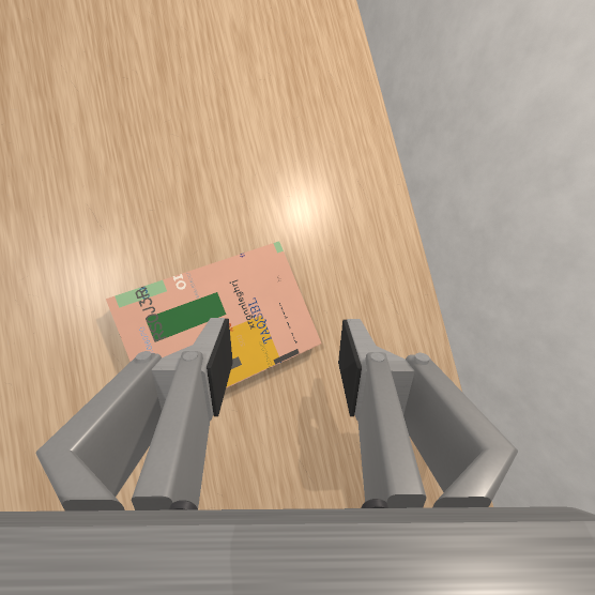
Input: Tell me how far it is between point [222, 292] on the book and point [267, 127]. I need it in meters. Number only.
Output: 0.241
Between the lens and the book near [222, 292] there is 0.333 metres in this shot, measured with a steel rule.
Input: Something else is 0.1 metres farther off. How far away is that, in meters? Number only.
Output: 0.433
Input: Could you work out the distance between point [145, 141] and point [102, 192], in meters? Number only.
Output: 0.081
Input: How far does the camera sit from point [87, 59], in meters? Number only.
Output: 0.358
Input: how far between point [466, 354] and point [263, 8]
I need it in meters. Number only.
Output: 0.735
